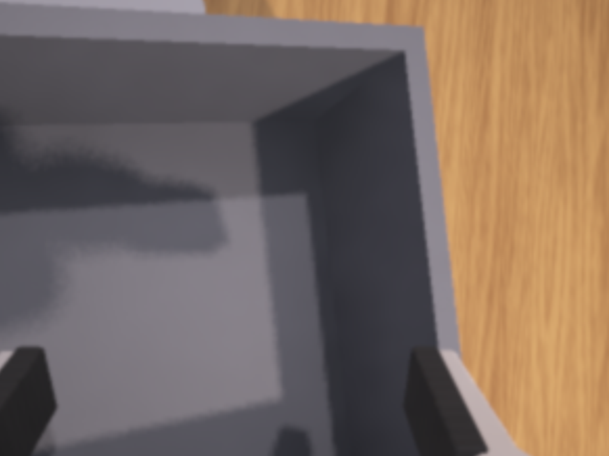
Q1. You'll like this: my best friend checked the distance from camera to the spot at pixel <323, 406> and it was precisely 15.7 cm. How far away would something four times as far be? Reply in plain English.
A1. Going by the figure you gave, it's 62.8 cm.

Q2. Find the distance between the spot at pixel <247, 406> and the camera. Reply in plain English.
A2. That's 14.8 cm.

